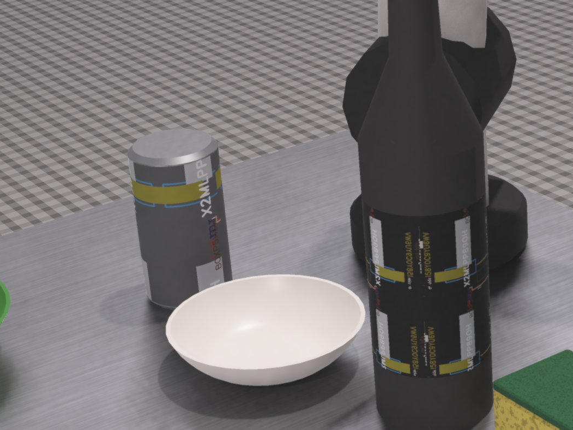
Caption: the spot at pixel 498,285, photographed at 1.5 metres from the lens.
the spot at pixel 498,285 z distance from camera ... 1.5 metres
